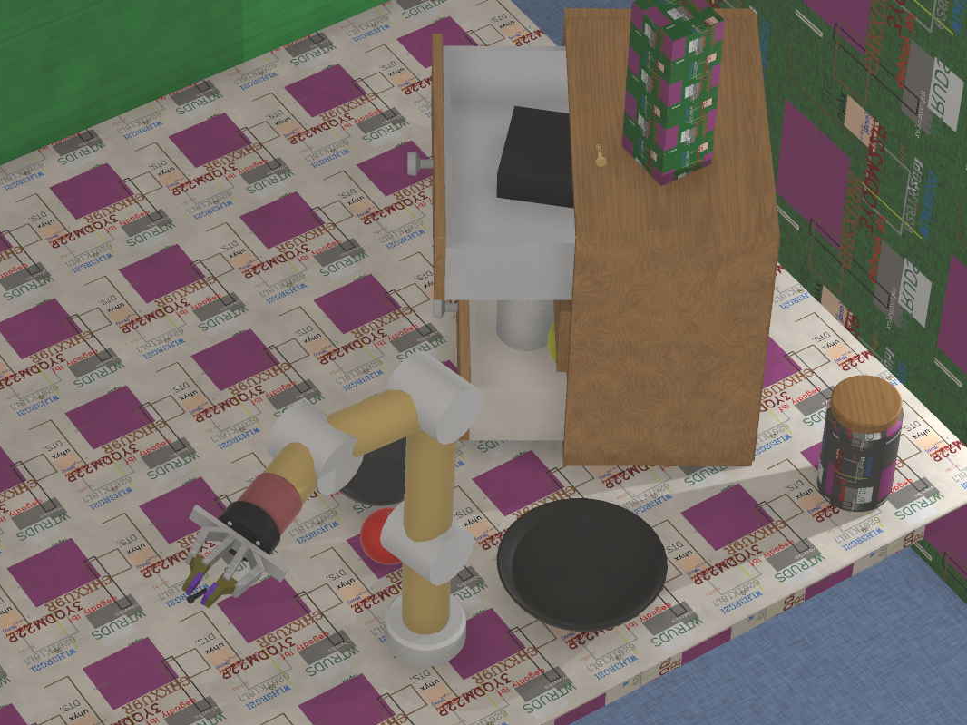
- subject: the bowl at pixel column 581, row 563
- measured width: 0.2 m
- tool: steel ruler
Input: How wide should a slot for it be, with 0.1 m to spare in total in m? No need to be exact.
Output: 0.3
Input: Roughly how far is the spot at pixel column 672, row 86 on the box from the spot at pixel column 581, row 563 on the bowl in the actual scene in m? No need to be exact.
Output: 0.6
